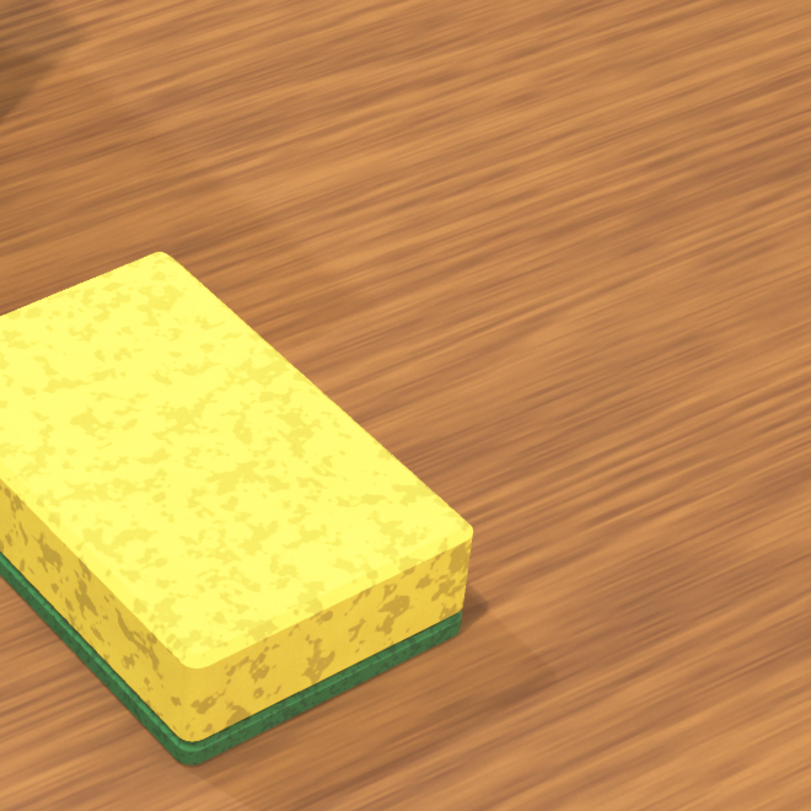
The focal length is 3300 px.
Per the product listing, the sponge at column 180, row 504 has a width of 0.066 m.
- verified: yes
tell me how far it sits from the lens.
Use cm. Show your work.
True size = 6.6 cm (given)
Edge pixels: (45, 622), (303, 376)
Apparent size = √((303 - 45)² + (622 - 376)²) = 356 px
Distance = focal length · true size / apparent size = 3300 · 6.6 / 356 = 61.2 cm
